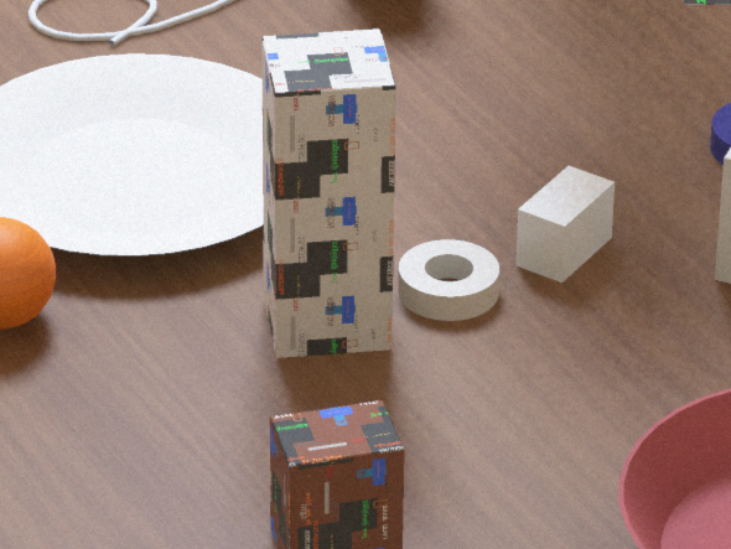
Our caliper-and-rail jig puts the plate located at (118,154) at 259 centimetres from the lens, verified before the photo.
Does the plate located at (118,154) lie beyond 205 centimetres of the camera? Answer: yes
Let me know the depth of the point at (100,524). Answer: 226 centimetres from the camera.
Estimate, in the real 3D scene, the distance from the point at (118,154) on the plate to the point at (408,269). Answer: I get 25 centimetres.
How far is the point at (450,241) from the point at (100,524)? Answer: 35 centimetres
